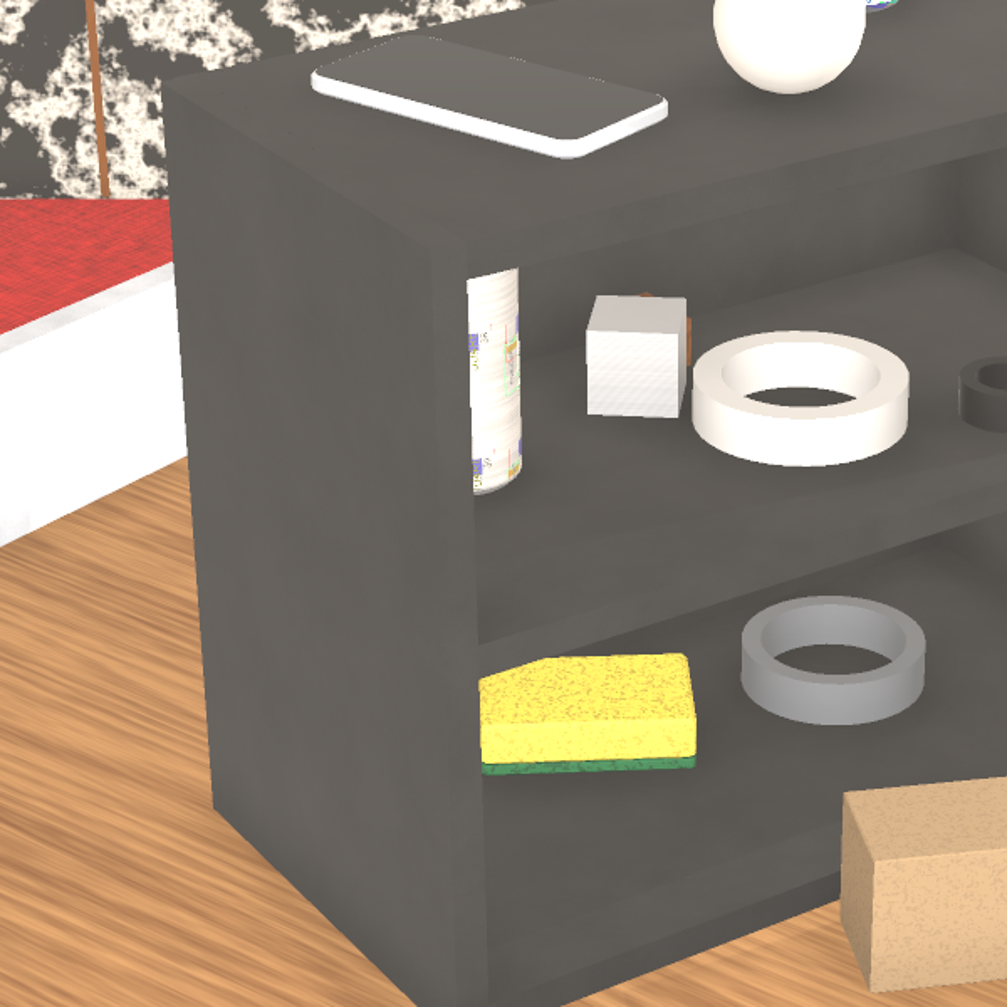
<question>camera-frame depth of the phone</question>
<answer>1.4 m</answer>
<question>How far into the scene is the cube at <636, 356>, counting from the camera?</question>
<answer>1.5 m</answer>
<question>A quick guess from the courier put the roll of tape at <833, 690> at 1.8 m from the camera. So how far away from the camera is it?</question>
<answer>1.6 m</answer>
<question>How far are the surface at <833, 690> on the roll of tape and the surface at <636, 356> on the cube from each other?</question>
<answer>0.2 m</answer>
